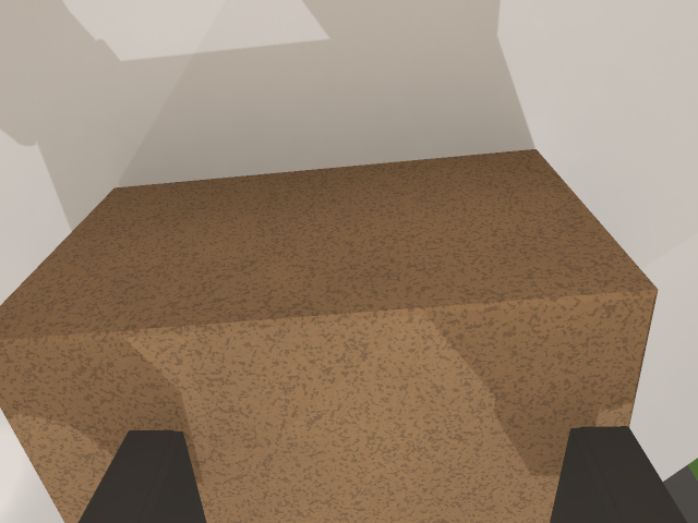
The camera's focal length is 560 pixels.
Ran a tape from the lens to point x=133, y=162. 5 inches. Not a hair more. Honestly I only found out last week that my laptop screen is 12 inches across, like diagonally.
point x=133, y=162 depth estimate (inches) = 5
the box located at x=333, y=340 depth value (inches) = 3
